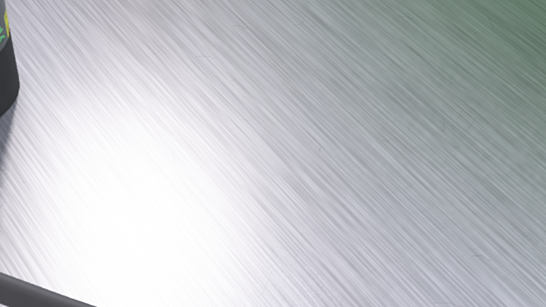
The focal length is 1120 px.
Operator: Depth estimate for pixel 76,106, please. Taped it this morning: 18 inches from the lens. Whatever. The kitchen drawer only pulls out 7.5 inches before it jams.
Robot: From what you told me, 18 inches.
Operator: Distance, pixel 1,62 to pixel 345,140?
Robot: It comes to 5.5 inches.
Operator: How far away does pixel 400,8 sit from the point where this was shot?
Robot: The depth is 20 inches.
